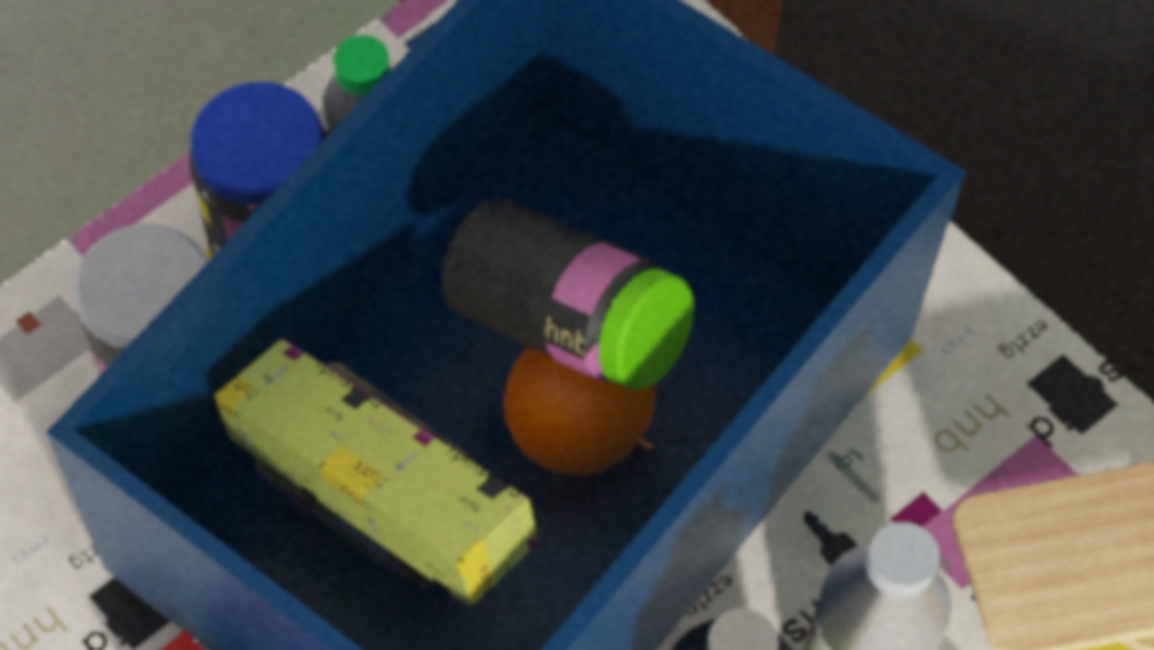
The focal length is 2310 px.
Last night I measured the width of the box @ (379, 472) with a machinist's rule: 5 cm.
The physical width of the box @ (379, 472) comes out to 5 cm.
